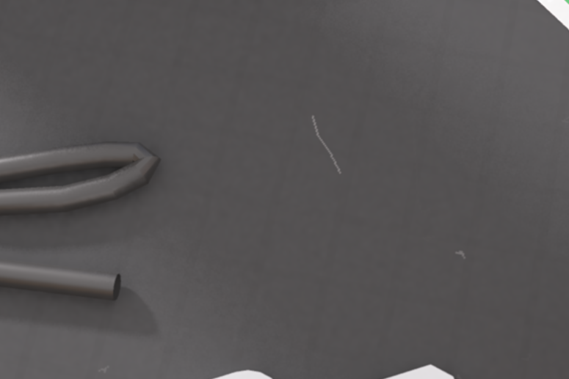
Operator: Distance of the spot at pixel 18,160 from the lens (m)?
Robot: 0.217
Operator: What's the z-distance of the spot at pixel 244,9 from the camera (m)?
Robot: 0.229
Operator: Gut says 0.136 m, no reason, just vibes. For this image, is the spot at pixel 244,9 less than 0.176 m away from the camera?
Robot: No.
